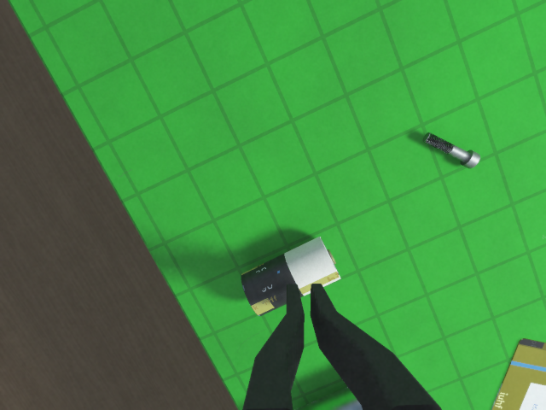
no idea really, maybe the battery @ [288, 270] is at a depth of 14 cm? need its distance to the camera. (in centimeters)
18.7
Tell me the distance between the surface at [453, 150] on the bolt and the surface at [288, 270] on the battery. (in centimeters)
11
